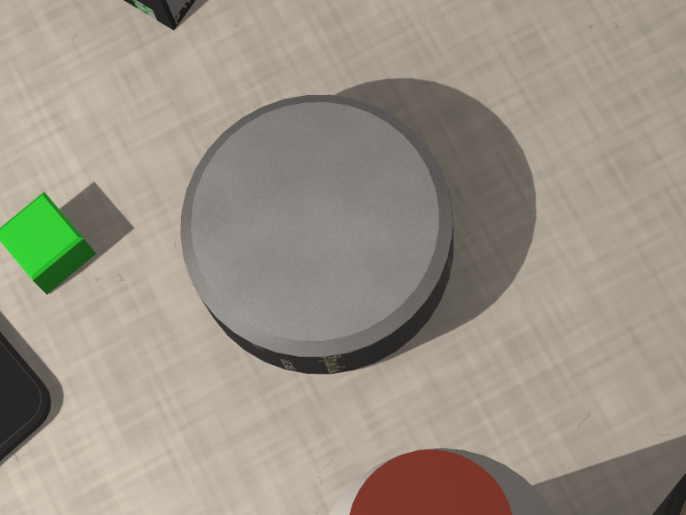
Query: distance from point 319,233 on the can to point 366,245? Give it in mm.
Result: 15
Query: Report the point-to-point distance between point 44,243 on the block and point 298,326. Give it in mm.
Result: 90
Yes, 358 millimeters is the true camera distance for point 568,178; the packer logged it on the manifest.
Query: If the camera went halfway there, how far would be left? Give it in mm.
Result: 179
